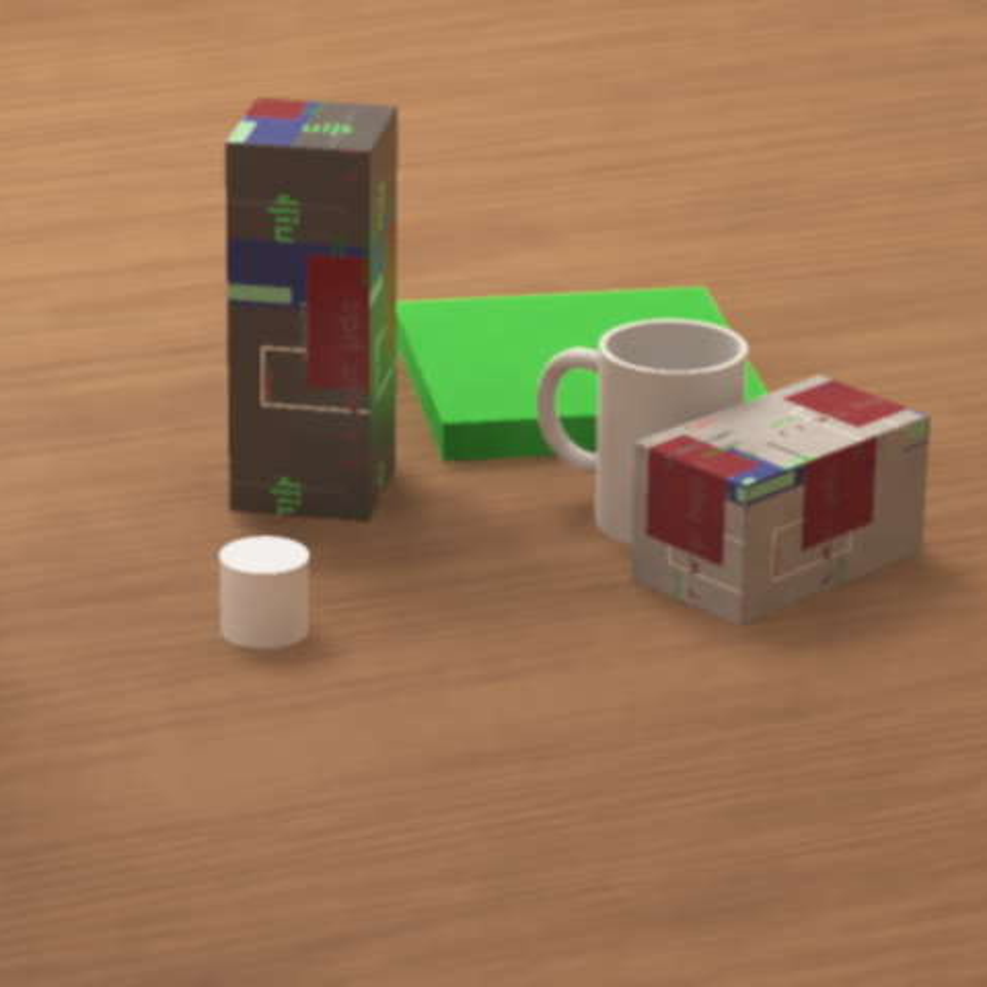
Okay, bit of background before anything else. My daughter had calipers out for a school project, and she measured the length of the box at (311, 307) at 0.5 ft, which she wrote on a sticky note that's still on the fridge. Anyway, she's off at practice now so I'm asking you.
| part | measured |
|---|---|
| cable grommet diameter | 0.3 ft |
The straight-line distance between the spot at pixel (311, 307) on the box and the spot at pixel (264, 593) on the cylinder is 0.4 ft.
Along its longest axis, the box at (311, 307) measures 0.5 ft.
